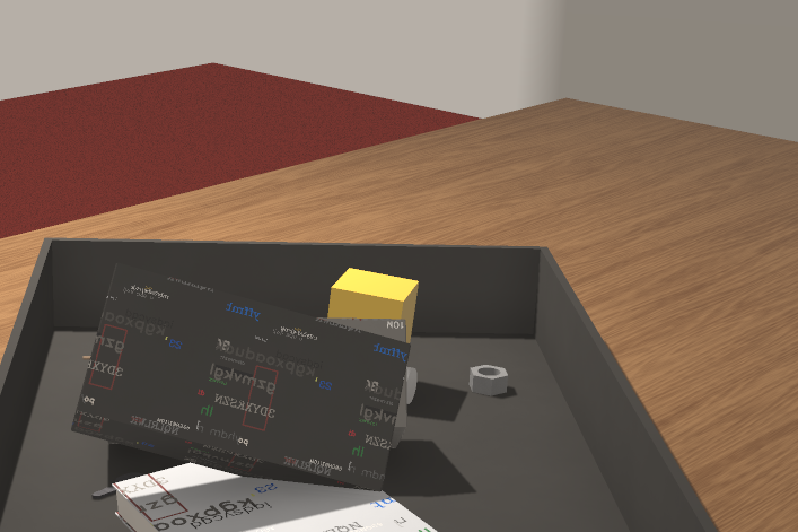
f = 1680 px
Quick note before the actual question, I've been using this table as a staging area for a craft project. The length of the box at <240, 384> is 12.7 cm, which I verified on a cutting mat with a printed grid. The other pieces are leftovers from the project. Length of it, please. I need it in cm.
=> 12.7 cm, as you mentioned.
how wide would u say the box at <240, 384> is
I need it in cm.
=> 7.1 cm wide.
